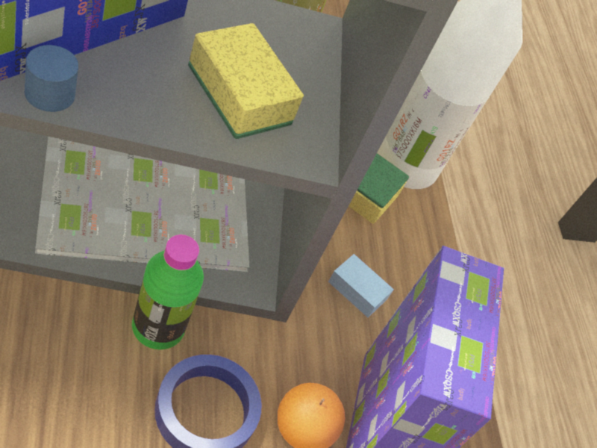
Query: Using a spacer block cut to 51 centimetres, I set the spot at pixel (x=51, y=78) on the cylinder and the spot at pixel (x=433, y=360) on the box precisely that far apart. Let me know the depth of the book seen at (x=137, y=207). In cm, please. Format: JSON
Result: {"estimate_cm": 127.3}
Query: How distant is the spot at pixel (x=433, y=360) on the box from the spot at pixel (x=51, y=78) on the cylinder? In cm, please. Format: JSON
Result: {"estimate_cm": 51}
